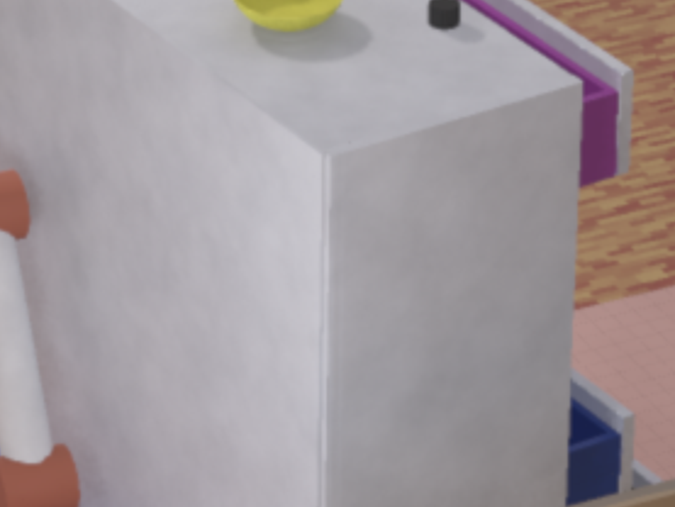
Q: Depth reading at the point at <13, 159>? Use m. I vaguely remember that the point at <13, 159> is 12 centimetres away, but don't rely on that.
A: 4.33 m
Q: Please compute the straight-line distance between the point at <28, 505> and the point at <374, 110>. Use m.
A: 0.53 m
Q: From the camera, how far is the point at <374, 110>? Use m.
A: 3.94 m
